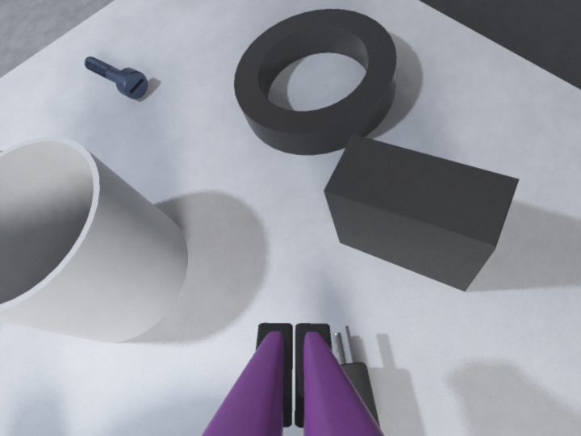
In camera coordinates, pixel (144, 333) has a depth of 0.23m.
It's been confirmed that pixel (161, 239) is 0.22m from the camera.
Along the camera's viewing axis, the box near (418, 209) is 0.16m out.
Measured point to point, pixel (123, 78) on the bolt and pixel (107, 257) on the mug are 0.19m apart.
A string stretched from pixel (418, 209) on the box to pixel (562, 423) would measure 0.12m.
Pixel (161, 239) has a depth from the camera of 0.22m.
